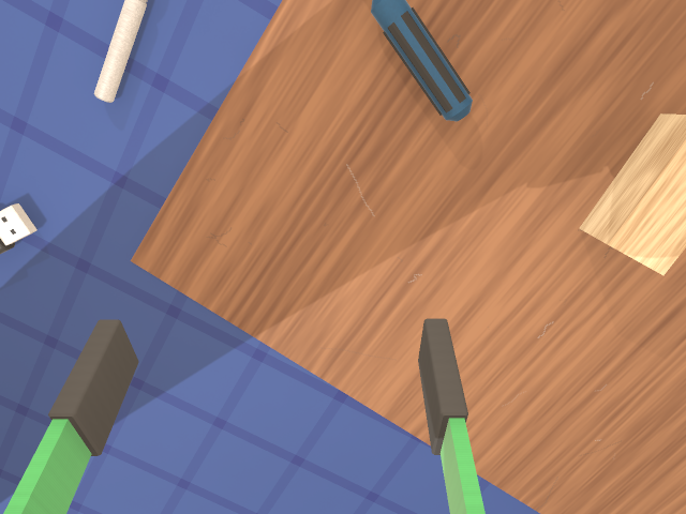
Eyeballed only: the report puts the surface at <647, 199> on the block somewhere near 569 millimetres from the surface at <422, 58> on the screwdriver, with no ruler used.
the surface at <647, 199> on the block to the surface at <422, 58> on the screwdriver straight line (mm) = 86
